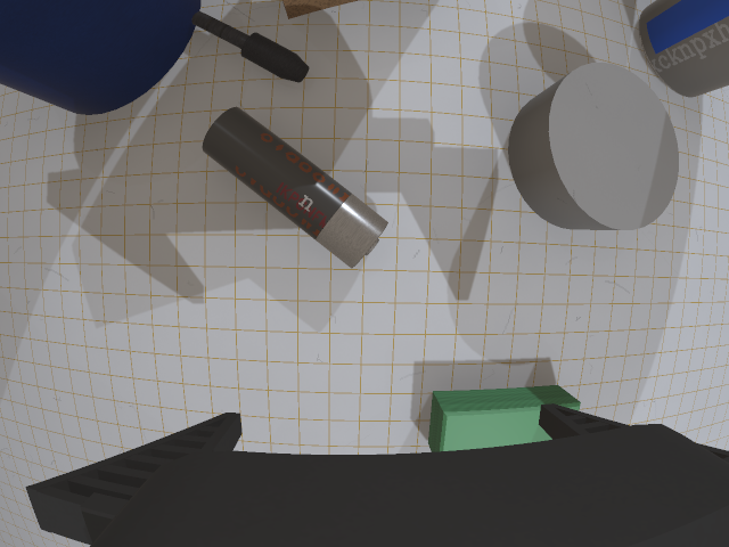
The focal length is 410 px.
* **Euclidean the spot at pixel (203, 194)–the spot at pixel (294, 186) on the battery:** 4.5 cm
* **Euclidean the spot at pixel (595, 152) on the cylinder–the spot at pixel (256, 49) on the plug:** 12.7 cm
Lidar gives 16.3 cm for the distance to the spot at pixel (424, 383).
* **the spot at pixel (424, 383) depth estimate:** 16.3 cm
